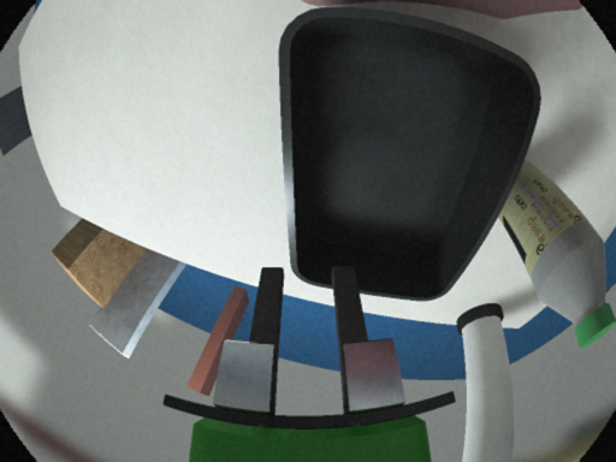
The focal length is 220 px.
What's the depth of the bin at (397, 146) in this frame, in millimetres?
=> 159 mm
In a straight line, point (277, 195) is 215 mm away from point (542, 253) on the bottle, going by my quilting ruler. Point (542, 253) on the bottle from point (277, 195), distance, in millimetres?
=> 215 mm
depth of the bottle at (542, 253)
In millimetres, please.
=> 76 mm
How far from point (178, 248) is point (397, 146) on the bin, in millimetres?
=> 337 mm
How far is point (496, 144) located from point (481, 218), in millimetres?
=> 51 mm
